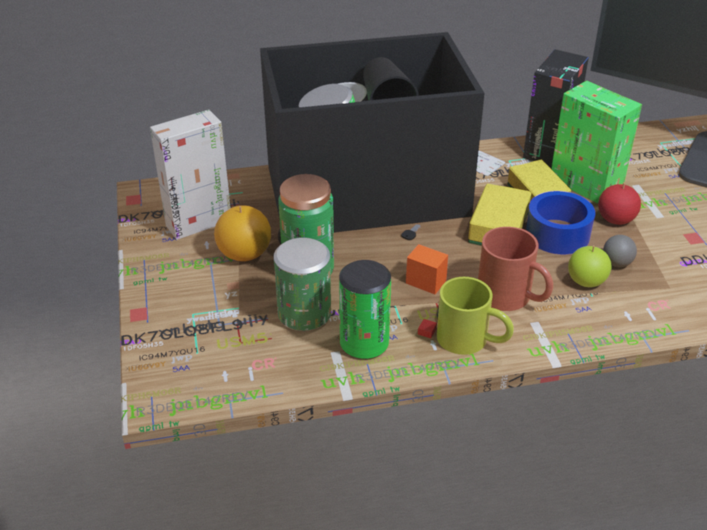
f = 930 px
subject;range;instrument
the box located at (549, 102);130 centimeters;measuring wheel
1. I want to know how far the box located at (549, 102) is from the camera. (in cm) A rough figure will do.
130 centimeters.
